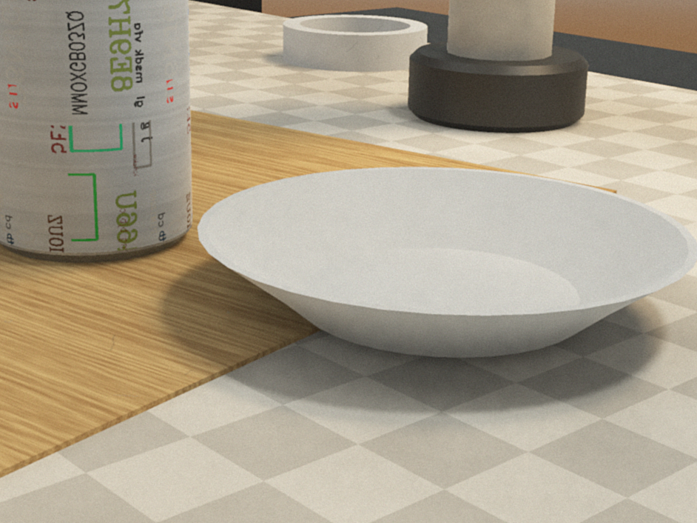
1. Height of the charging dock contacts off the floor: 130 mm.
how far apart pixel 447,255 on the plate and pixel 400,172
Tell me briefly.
Straight line: 46 mm.
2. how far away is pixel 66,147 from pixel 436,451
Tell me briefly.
Close to 180 mm.
